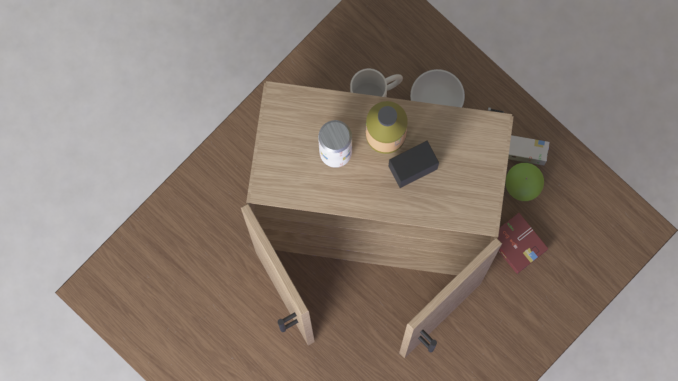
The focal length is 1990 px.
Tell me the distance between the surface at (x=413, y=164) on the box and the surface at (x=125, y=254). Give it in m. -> Just about 0.81 m.
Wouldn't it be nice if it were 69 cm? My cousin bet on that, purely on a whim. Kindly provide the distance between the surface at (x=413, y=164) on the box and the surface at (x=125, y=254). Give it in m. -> 0.81 m or so.
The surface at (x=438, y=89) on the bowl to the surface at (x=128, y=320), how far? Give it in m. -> I get 0.74 m.
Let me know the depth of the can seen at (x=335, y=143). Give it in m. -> That's 3.14 m.
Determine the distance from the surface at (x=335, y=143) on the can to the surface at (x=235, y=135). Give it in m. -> They're about 0.72 m apart.
